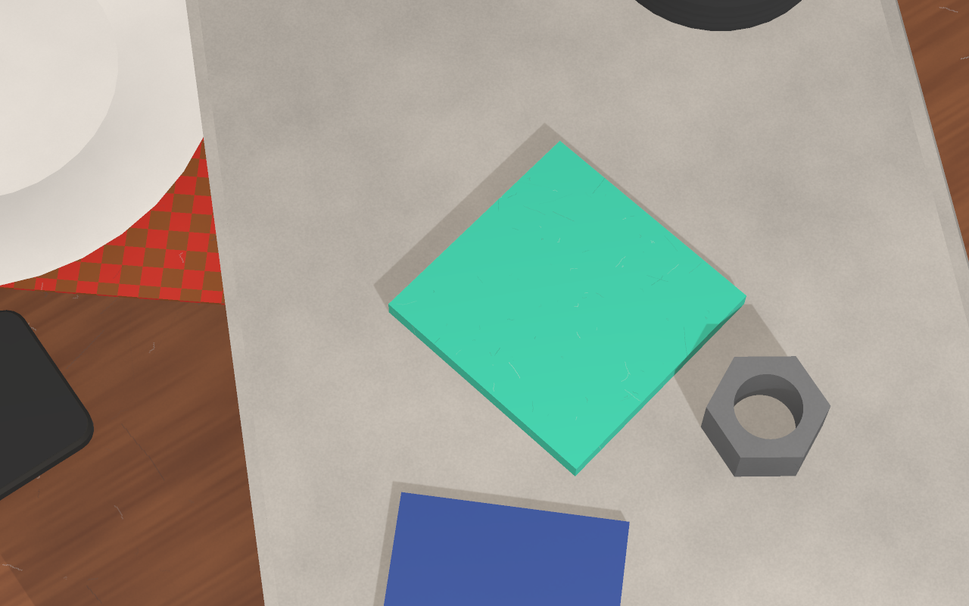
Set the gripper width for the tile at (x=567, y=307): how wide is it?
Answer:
7.9 cm
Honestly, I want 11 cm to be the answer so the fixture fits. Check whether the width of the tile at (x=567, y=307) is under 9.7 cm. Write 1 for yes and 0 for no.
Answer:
1
